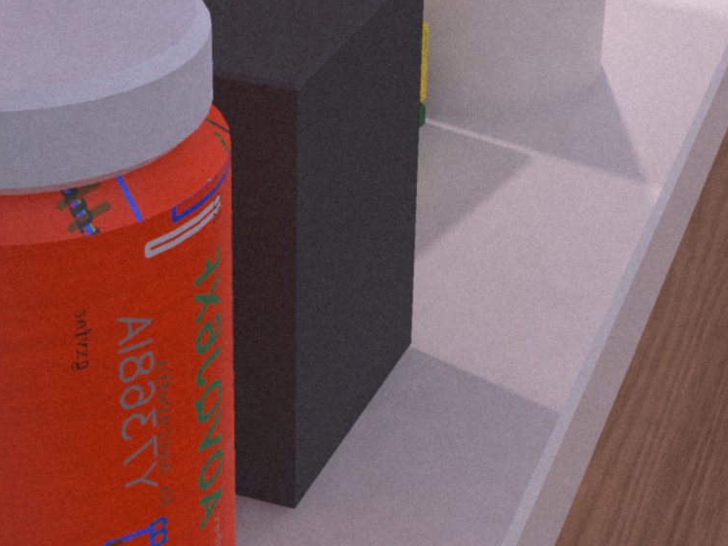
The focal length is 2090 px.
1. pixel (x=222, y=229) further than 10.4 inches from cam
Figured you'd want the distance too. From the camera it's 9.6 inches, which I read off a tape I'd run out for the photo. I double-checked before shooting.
no
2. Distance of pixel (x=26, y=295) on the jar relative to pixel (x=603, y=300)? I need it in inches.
6.6 inches
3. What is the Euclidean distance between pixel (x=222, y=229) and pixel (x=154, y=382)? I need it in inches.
0.8 inches
